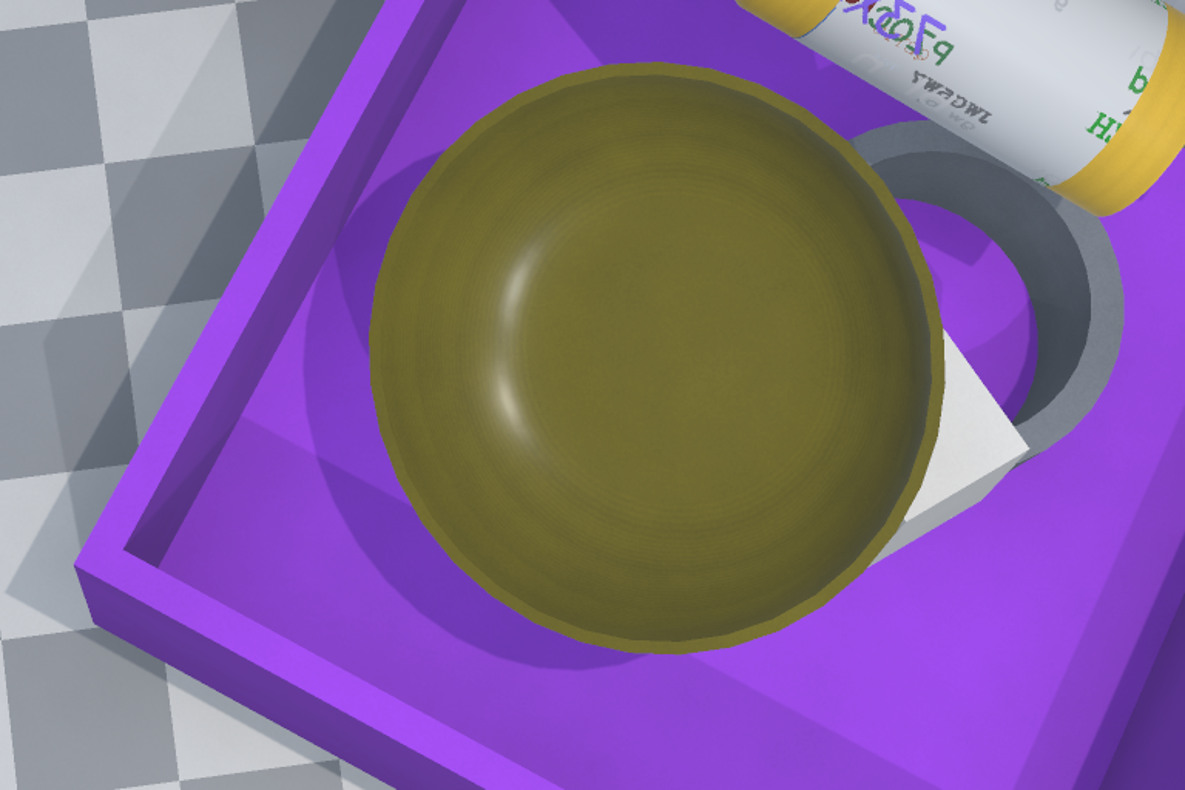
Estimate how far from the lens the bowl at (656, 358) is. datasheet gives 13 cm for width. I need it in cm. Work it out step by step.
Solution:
Physical size ≈ 13.0 cm (as stated)
Opposite edges: (371, 357), (943, 357)
Size in pixels = 943 - 371 = 572 px
Focal length ≈ 2820 px
Depth = focal length · physical size / size in pixels = 2820 · 13.0 / 572 = 64.1 cm
